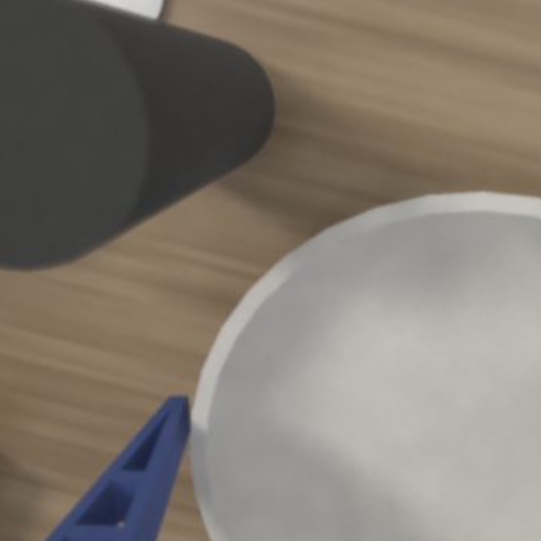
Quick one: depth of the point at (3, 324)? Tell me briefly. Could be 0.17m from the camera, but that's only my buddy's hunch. Maybe 0.146m.
